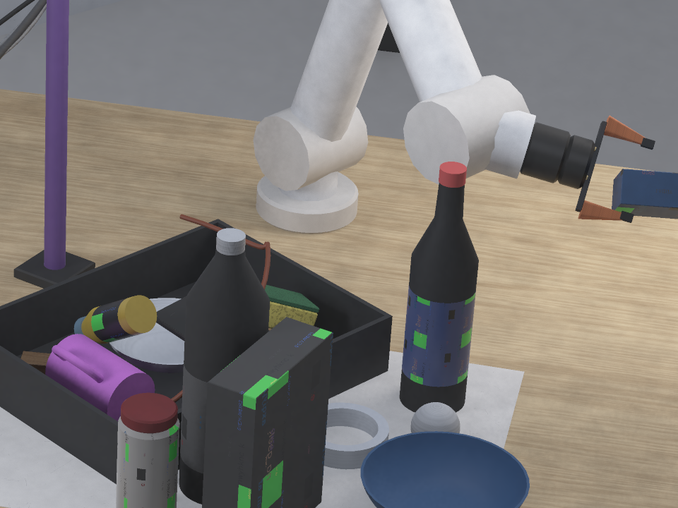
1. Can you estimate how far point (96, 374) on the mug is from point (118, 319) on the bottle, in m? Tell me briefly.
approx 0.09 meters
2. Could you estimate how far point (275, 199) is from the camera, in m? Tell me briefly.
It's about 3.5 meters away.
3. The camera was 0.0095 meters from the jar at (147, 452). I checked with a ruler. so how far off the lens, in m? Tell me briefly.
That 0.0095 meters doesn't fit this picture. I'd estimate 2.82 meters.
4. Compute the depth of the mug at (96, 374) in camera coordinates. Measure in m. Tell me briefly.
Somewhere near 3.03 meters.
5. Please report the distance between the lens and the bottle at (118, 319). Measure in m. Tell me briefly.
About 3.09 meters.
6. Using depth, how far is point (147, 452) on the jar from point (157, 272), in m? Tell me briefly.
approx 0.52 meters
